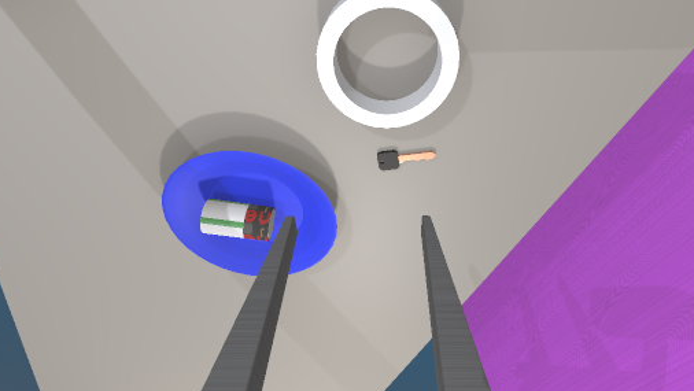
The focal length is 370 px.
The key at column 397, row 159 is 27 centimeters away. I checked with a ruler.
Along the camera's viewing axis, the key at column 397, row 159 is 27 centimeters out.
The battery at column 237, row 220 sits 29 centimeters from the camera.
